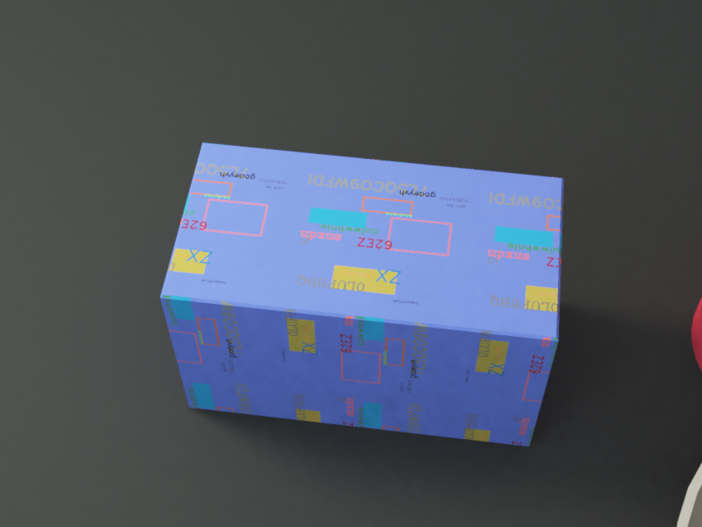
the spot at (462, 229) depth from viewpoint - 359 millimeters
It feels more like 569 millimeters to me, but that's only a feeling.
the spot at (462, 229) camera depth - 359 millimeters
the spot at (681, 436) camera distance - 397 millimeters
